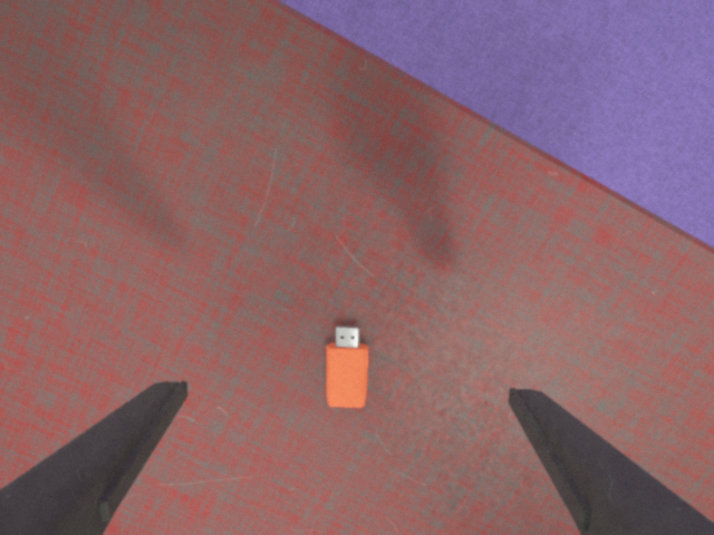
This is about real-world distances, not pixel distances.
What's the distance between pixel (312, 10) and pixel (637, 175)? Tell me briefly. Close to 76.7 cm.
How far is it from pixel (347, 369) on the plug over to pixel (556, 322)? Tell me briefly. Roughly 7.3 cm in a straight line.
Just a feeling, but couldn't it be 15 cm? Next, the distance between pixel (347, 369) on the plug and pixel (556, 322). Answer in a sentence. They're about 7.3 cm apart.
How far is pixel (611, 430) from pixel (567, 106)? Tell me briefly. Straight line: 101.2 cm.
